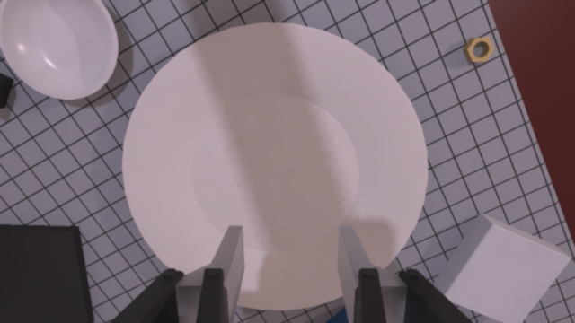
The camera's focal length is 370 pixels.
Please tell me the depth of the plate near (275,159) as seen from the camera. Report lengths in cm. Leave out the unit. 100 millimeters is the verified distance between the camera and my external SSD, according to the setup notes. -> 28.8
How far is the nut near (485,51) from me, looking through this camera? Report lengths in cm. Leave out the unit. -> 26.2
